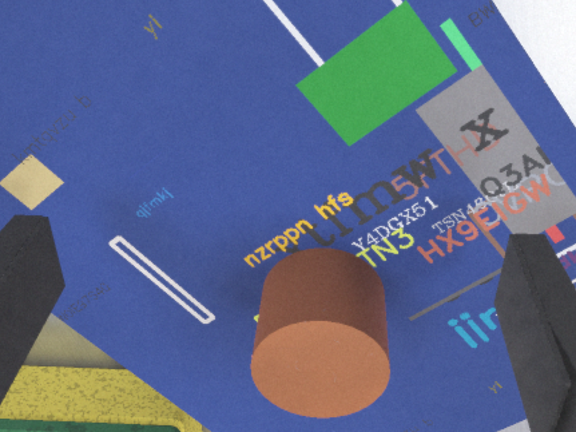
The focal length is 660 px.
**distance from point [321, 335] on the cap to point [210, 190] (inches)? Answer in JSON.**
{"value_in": 1.7}

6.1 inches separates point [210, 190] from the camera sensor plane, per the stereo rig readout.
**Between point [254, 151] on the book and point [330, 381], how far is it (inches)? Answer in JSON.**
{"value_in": 2.2}

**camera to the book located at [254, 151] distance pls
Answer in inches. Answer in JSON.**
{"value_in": 5.8}

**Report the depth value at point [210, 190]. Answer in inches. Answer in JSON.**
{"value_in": 6.1}

